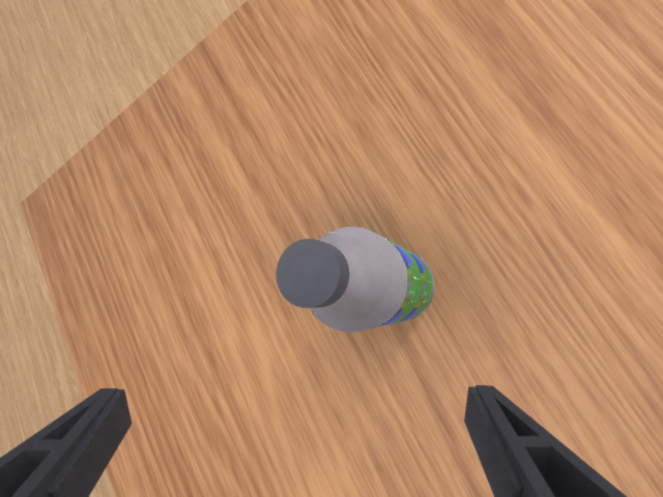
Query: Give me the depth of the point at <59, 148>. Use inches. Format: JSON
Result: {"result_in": 71.6}
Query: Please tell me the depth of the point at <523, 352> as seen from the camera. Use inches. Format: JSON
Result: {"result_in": 12.4}
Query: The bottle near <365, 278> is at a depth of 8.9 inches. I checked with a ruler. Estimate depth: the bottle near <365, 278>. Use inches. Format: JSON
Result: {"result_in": 8.9}
